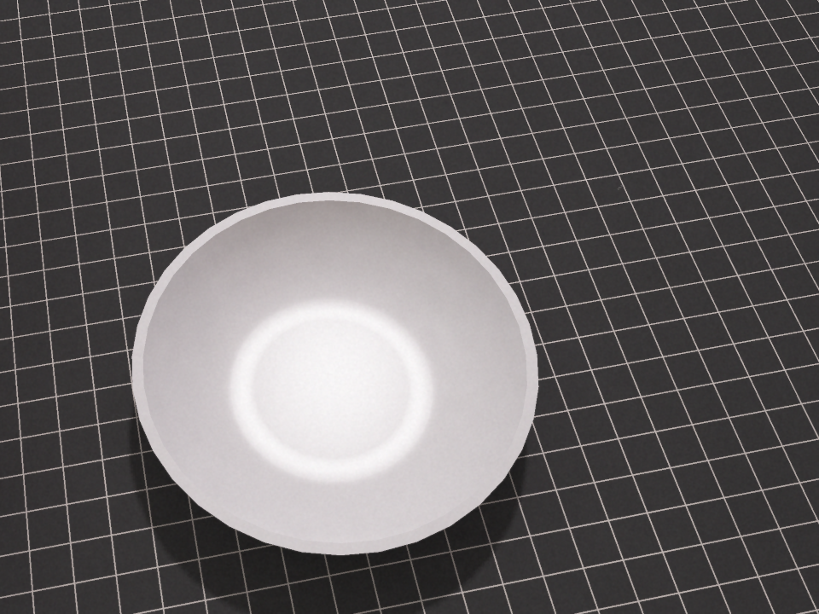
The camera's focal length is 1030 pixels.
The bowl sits 0.297 meters from the camera.
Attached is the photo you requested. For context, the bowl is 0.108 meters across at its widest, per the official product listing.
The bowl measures 0.108 meters across.
